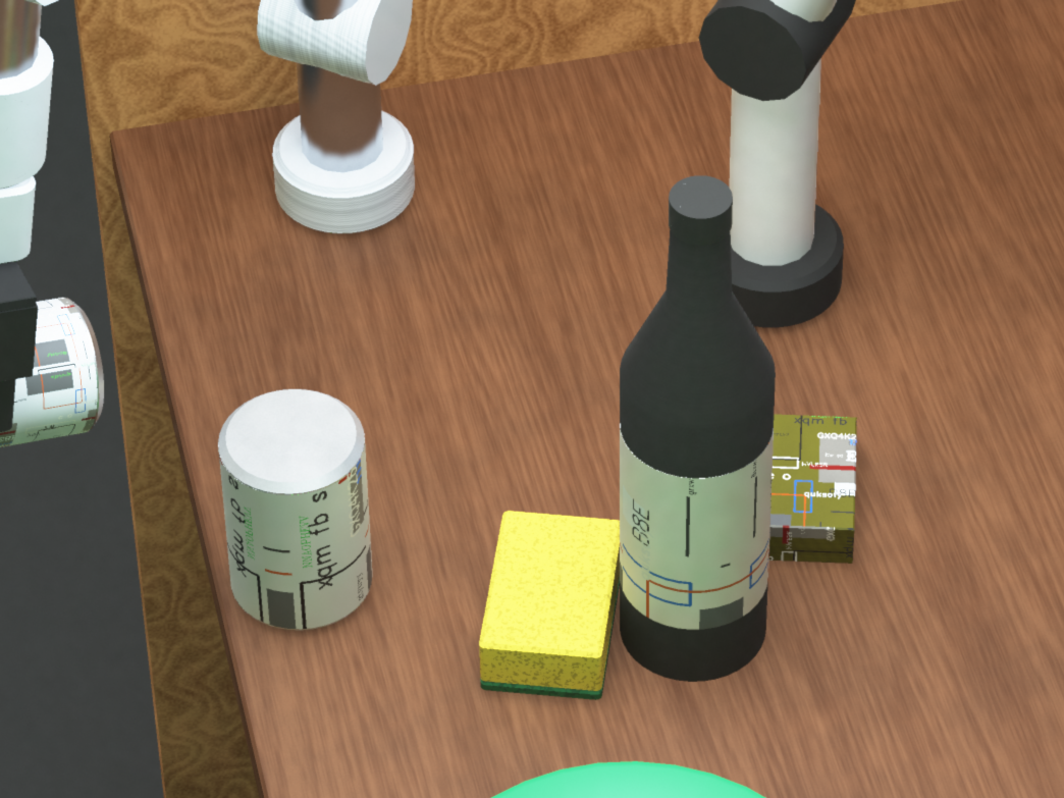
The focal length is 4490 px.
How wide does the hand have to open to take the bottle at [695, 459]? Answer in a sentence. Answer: It measures about 0.07 m.
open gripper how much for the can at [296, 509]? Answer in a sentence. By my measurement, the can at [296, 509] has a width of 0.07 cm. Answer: That 0.07 cm doesn't fit this picture. I'd estimate 0.07 m.
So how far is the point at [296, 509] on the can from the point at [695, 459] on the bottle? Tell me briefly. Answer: Looks like 0.21 m.
